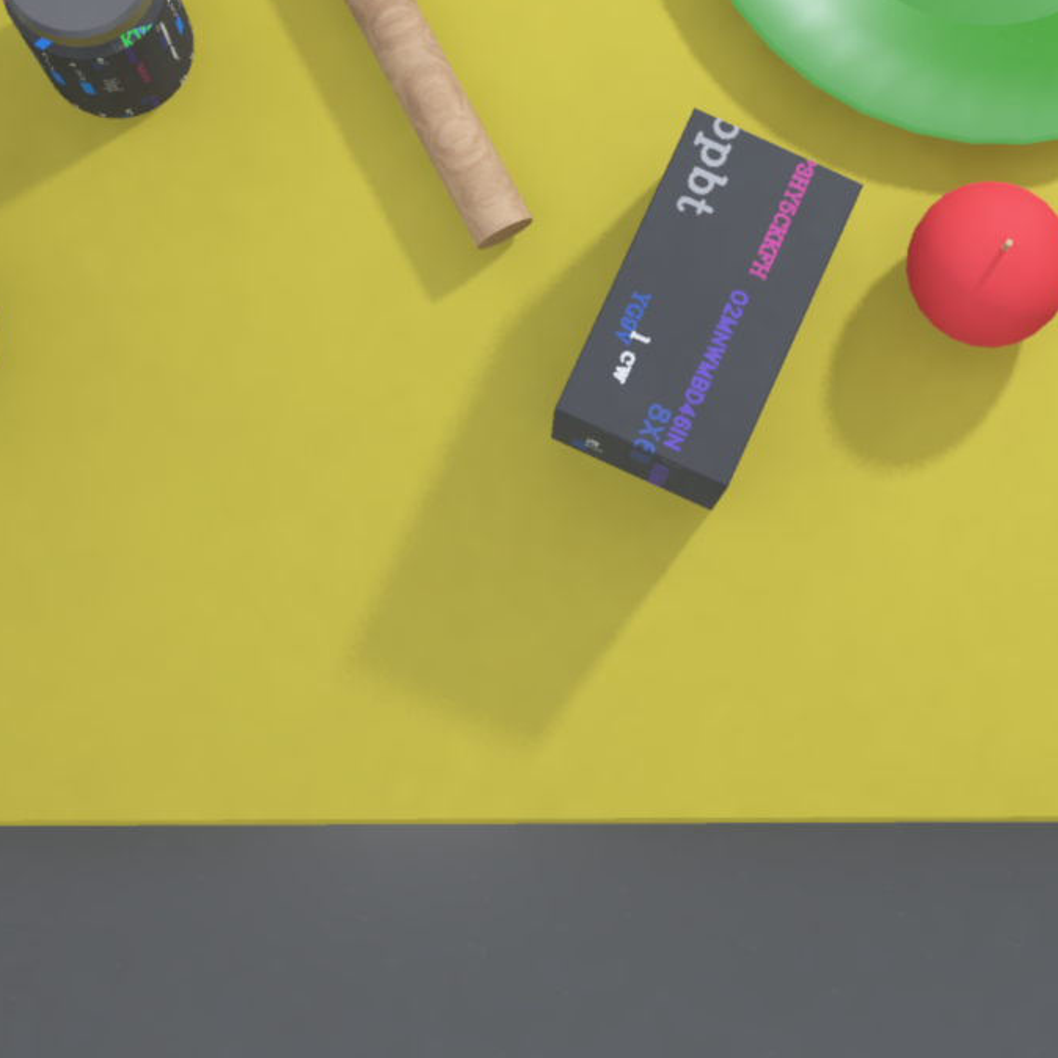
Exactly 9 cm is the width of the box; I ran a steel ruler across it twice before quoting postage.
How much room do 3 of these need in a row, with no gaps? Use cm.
27 cm.
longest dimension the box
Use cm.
18 cm.
